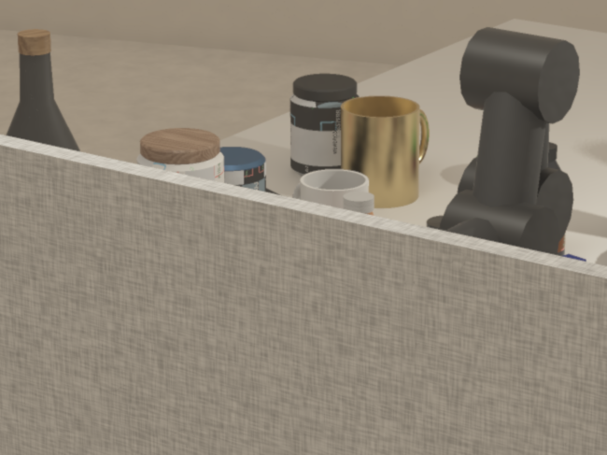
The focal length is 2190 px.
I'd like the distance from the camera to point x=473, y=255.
4.7 ft
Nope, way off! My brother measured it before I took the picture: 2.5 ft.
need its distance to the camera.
2.5 ft
